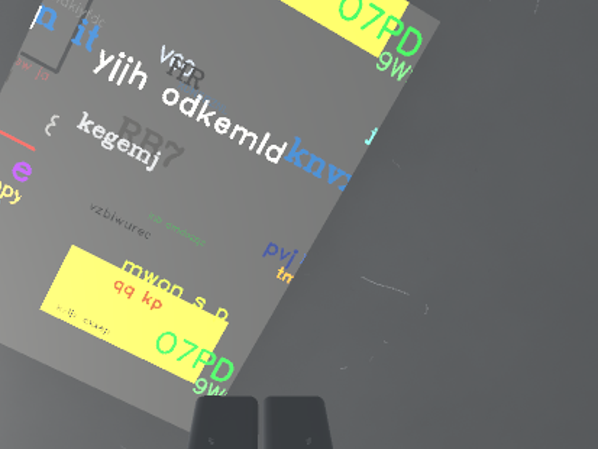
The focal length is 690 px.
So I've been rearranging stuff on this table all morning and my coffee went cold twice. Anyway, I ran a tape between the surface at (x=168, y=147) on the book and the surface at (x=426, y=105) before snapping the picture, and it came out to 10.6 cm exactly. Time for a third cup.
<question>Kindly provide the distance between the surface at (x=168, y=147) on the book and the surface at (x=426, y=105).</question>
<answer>It's 10.6 cm, as stated.</answer>
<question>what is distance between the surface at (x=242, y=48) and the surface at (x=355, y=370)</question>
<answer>It comes to 14.6 cm.</answer>
